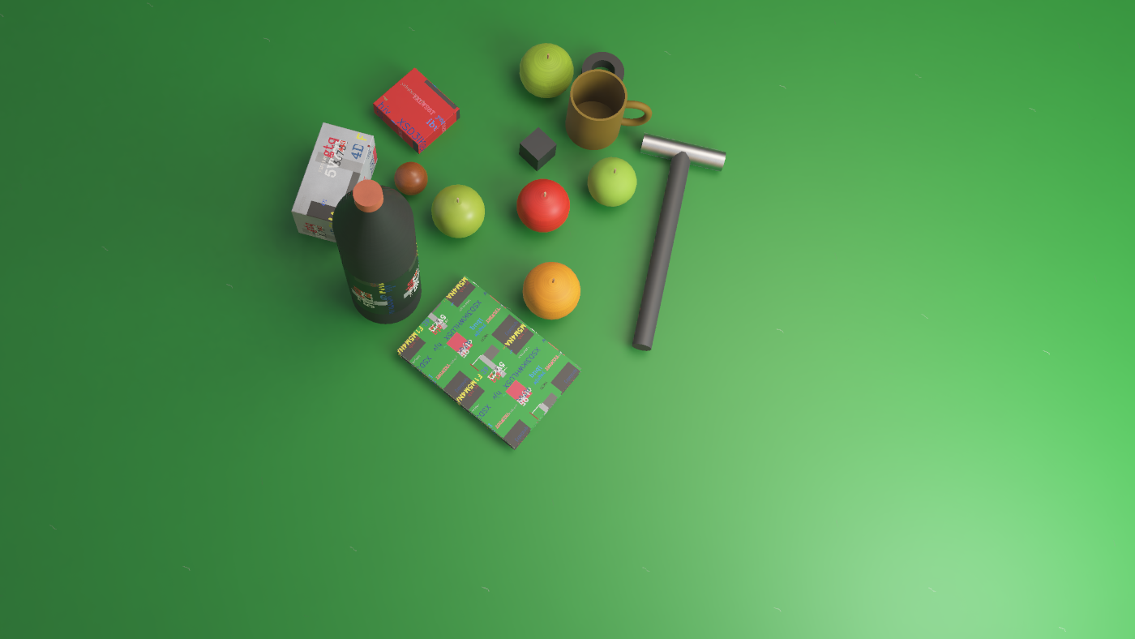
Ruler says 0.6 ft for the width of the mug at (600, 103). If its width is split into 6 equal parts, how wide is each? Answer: 0.1 ft
